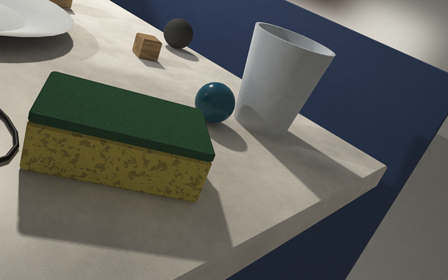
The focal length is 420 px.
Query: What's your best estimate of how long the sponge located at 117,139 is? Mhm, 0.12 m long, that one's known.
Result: 0.12 m
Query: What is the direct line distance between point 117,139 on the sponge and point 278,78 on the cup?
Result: 0.216 m
